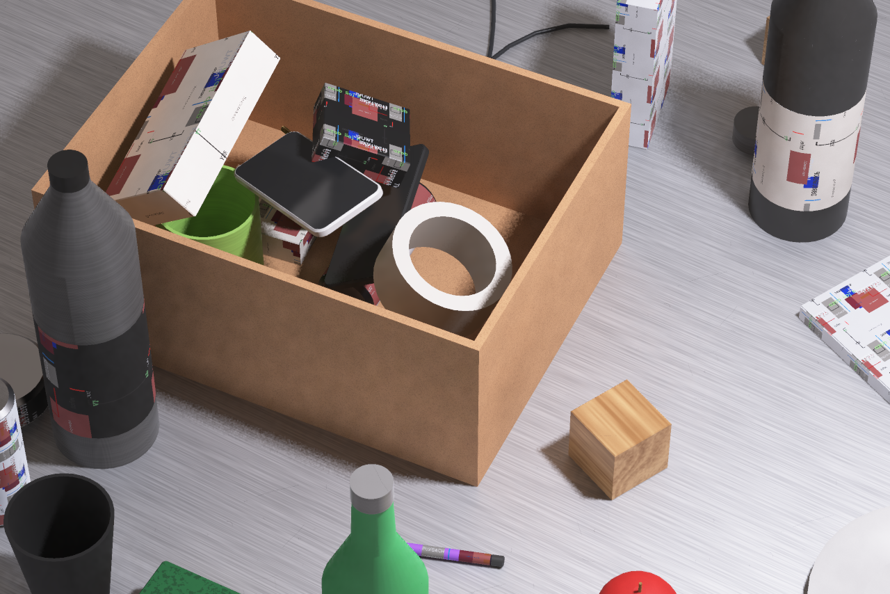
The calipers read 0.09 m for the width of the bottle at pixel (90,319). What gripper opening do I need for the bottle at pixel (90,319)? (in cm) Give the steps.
True span = 9.0 cm (as stated)
So the width is 9.0 cm.
